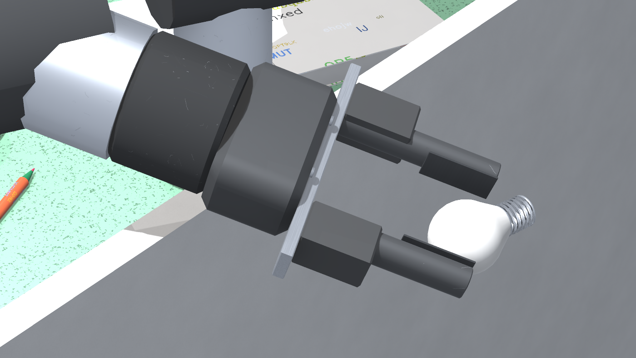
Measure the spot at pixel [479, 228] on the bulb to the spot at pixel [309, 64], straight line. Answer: 46.4 centimetres.
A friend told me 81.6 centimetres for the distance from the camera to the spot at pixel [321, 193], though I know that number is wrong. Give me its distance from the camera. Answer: 86 centimetres.
